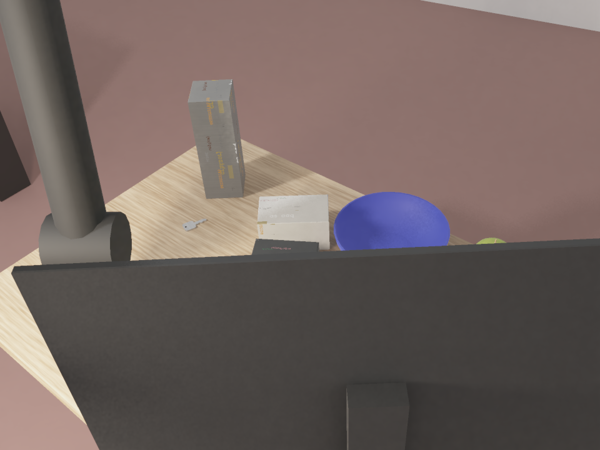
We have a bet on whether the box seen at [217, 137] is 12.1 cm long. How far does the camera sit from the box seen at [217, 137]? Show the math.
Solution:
True size ~ 22.7 cm
Opposite edges: (208, 80), (224, 197)
Size in pixels = sqrt((224 - 208)**2 + (197 - 80)**2) = 118 px
Focal length ~ 650 px
Depth = focal length * true size / size in pixels = 650 * 22.7 / 118 = 125.0 cm
